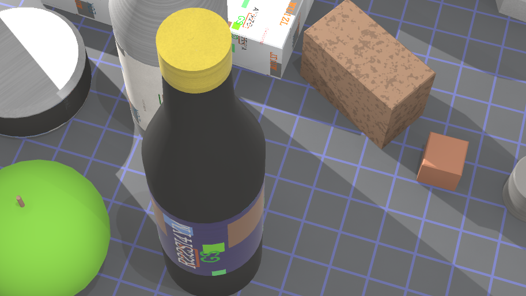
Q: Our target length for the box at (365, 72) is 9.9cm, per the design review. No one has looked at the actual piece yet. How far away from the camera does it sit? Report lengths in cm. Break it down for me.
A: Real size: about 9.1 cm
Opposite edges: (313, 24), (416, 118)
Size in the image = sqrt((416 - 313)^2 + (118 - 24)^2) = 139 px
Focal length: about 940 px
Distance from the camera = focal length * real size / size in the image = 940 * 9.1 / 139 = 61.5 cm
